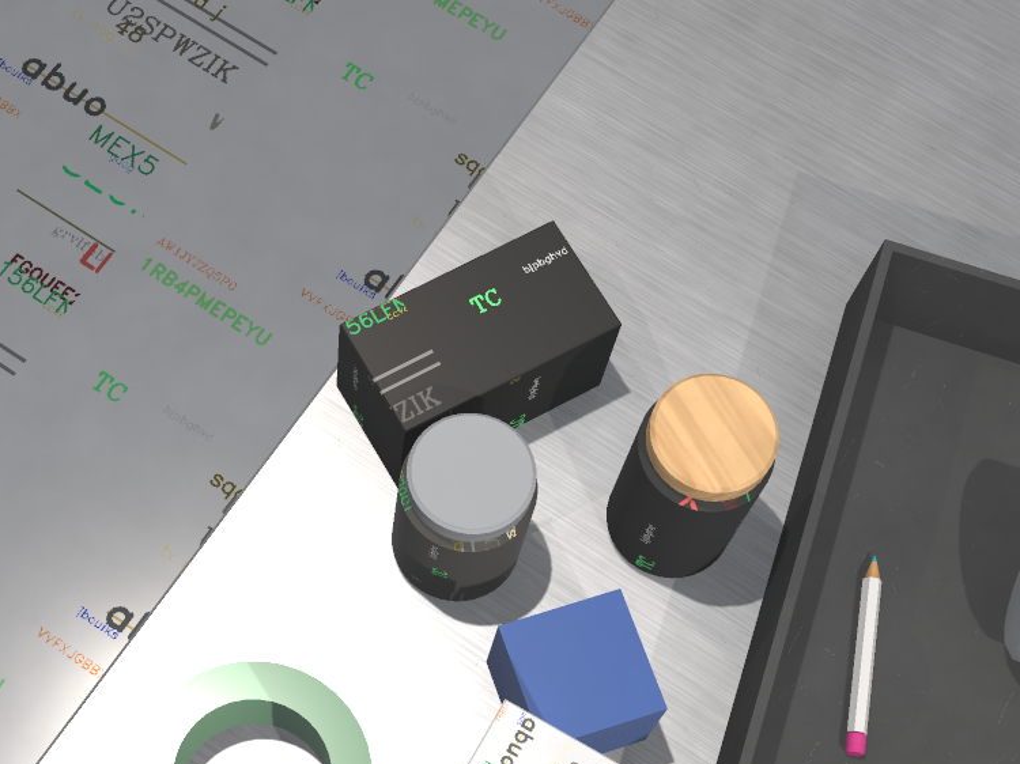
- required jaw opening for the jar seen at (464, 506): 6cm
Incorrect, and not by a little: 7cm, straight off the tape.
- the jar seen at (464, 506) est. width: 7cm
